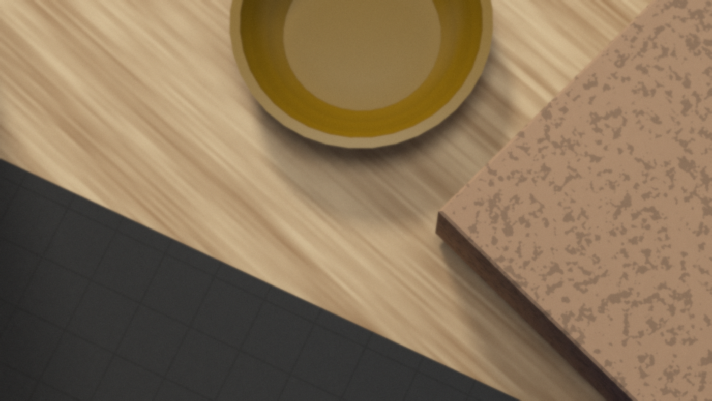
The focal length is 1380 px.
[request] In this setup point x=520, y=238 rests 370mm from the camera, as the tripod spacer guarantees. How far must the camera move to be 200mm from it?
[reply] 170mm.
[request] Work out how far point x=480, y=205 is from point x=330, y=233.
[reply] 54mm.
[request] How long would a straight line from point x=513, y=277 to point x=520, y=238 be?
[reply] 11mm.
